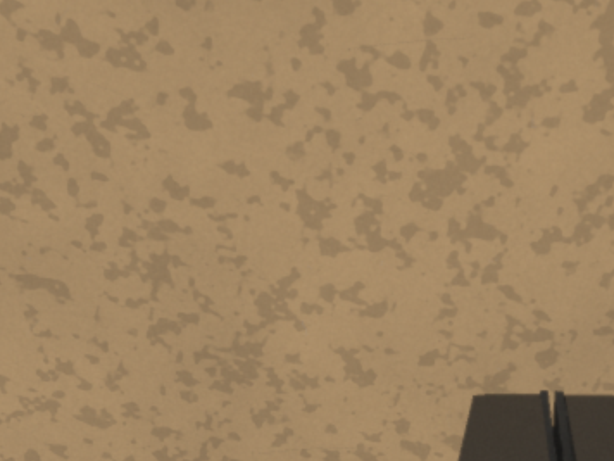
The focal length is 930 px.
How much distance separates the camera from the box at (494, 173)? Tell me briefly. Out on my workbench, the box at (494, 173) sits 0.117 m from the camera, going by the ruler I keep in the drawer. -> 0.117 m.
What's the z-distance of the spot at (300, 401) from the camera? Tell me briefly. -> It's 0.141 m away.
